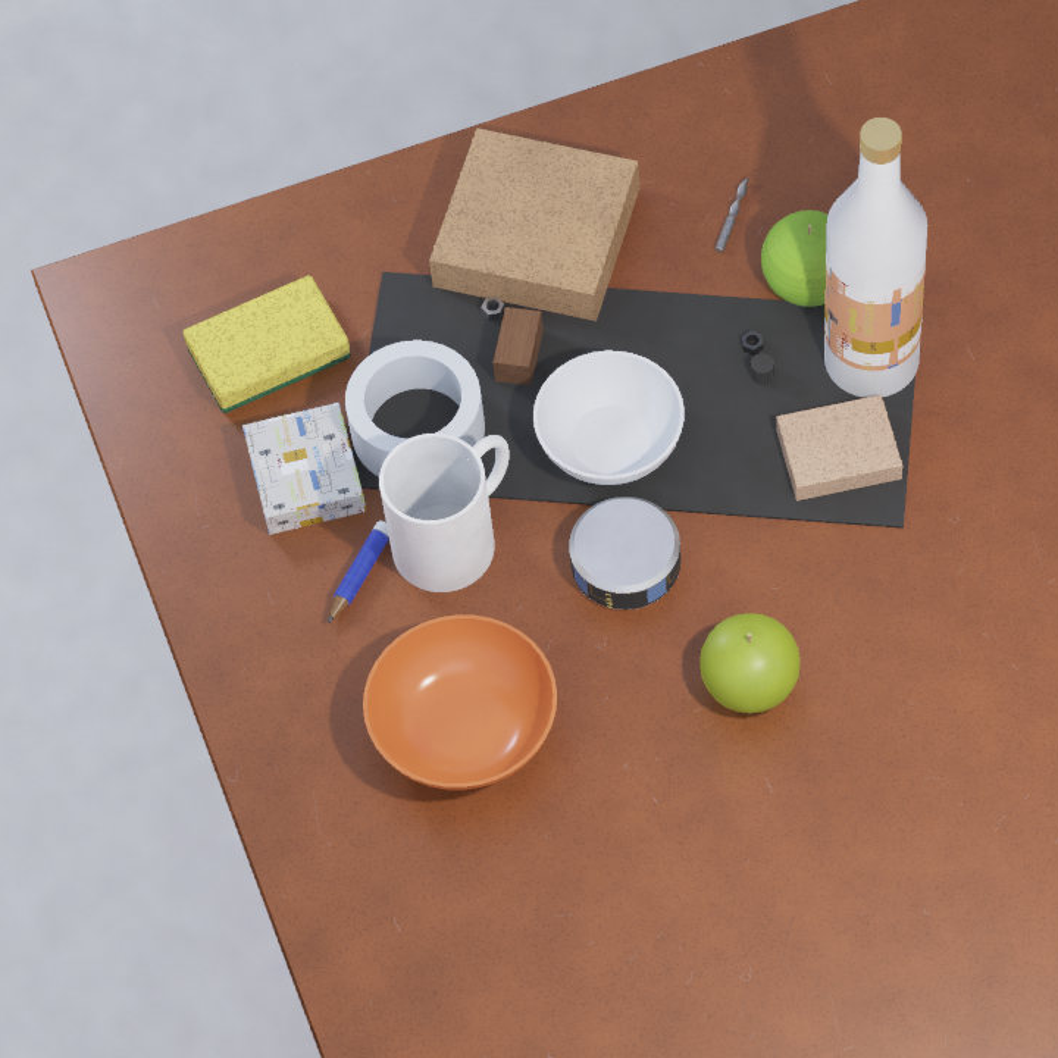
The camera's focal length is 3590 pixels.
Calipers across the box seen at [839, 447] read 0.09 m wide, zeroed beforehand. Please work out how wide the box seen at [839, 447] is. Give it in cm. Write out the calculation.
Physical size = 9.0 cm, as given
Answer: 9.0 cm
